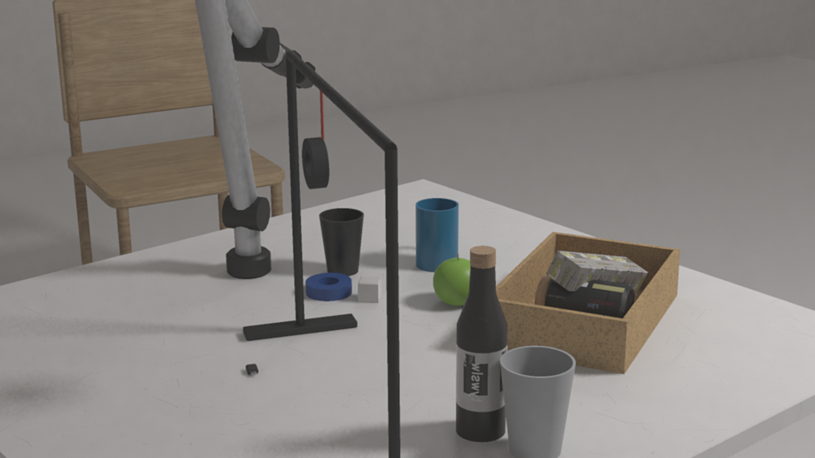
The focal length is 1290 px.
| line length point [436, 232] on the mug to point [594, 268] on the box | 0.33m |
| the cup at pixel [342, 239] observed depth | 2m |
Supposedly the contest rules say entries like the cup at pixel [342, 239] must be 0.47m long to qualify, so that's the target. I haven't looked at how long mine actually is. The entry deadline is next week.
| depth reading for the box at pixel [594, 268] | 1.79m |
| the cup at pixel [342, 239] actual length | 0.11m |
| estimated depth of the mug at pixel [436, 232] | 2.02m |
